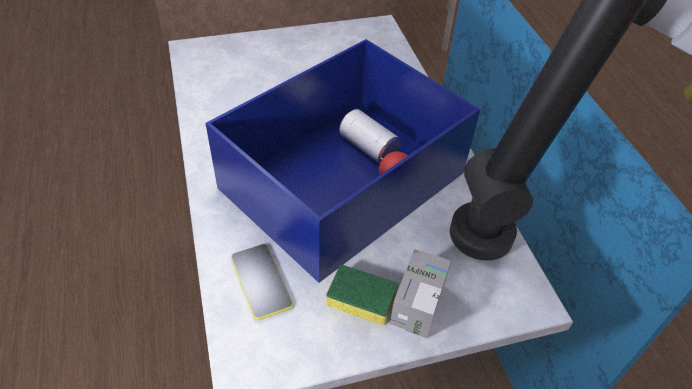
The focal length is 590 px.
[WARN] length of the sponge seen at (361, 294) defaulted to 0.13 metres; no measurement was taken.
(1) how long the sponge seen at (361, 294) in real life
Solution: about 0.105 metres
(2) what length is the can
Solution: about 0.125 metres
